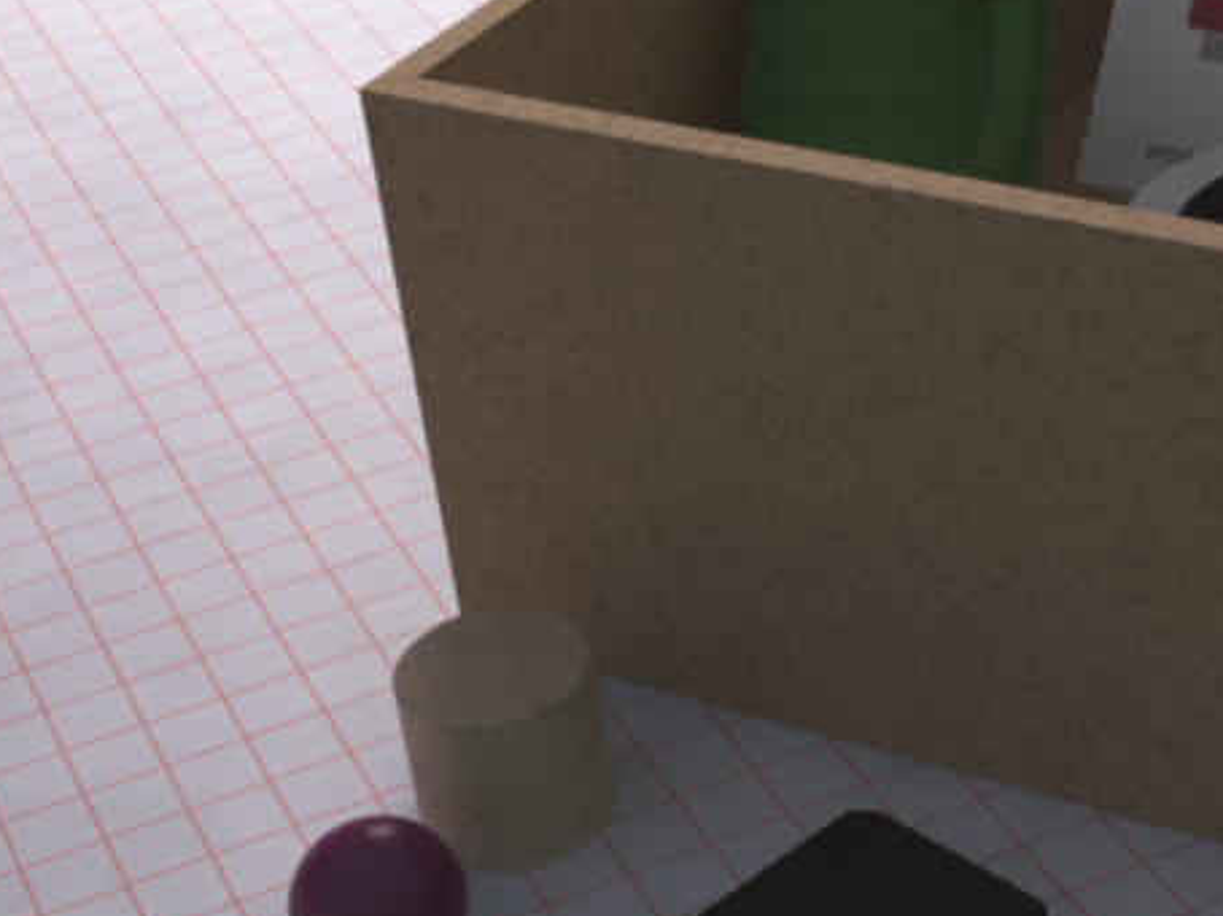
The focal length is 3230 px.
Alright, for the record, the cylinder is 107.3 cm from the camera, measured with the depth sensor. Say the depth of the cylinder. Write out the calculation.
Depth ≈ 107.3 cm (your figure)
So the depth is 107.3 cm.
